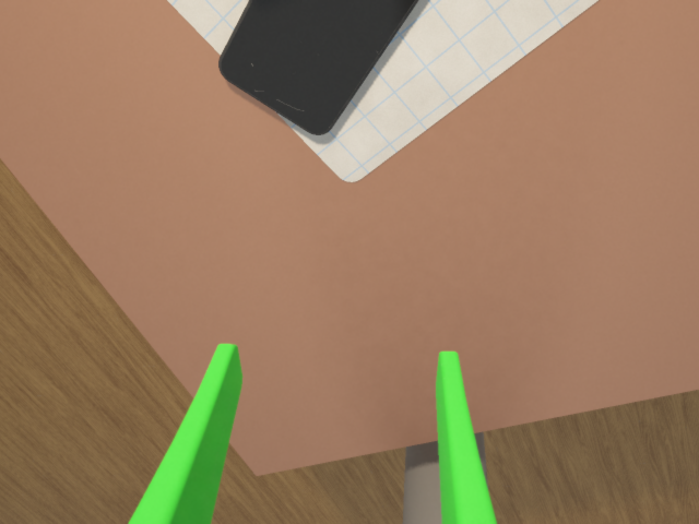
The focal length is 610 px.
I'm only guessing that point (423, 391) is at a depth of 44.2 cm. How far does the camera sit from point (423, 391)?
I'd say 49.6 cm.

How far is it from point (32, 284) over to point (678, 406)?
About 143.8 cm, straight-line.

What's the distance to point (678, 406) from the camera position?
It's 134.5 cm away.

